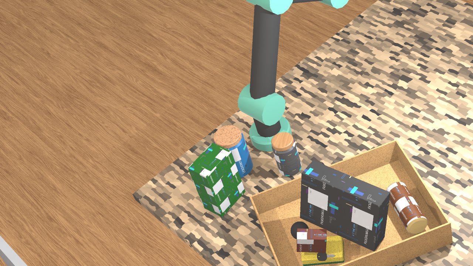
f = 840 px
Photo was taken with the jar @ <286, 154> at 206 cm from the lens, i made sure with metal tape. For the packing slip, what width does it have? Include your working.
Depth = 206.0 cm (from the question)
Edges: (274, 157), (297, 150)
Apparent span = sqrt((297 - 274)**2 + (157 - 150)**2) = 24 px
Real span = depth * apparent span / focal length = 206.0 * 24 / 840 = 5.9 cm
